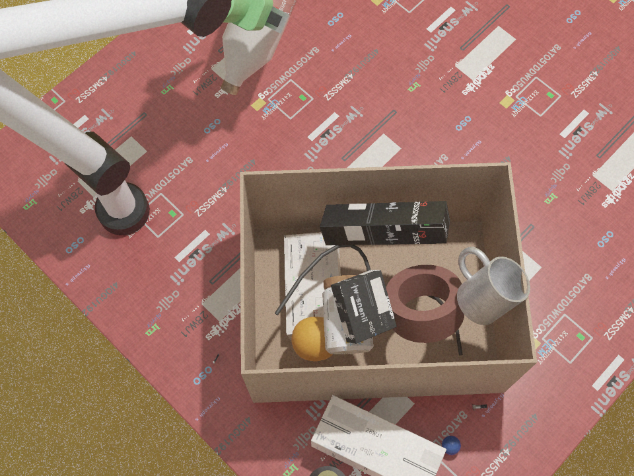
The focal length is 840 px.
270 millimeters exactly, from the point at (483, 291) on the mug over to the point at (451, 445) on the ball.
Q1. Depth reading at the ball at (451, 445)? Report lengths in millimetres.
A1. 1265 millimeters from the camera.

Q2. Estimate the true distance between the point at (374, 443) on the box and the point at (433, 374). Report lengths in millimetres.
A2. It comes to 149 millimeters.

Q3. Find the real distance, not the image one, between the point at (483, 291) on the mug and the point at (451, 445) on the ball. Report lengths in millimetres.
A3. It's 270 millimeters, as stated.

